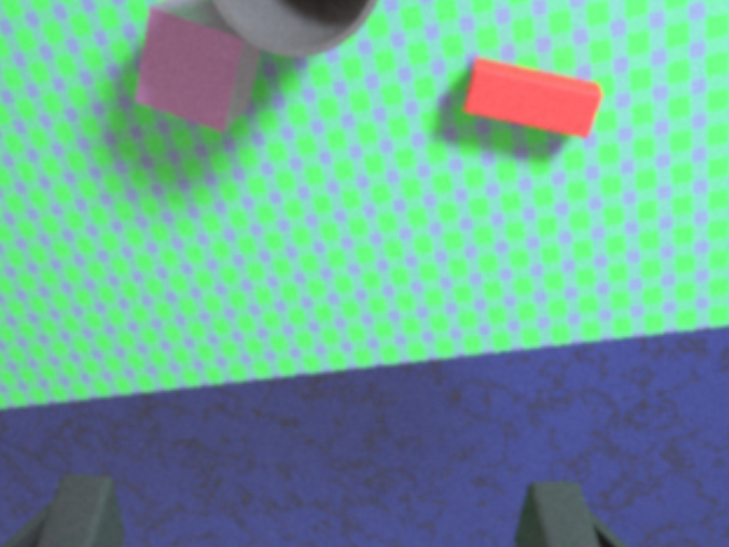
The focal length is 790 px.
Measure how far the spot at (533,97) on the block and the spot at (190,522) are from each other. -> Going straight from the spot at (533,97) on the block to the spot at (190,522) covers 174.5 centimetres.
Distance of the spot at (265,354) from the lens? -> Seen from the camera, the spot at (265,354) lies at a depth of 48.7 centimetres.
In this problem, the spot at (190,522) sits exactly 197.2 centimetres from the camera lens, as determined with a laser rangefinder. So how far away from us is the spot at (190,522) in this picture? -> Relative to the camera, the spot at (190,522) sits at a depth of 197.2 centimetres.
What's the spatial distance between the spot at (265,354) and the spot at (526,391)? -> Straight-line distance, the spot at (265,354) to the spot at (526,391): 122.5 centimetres.
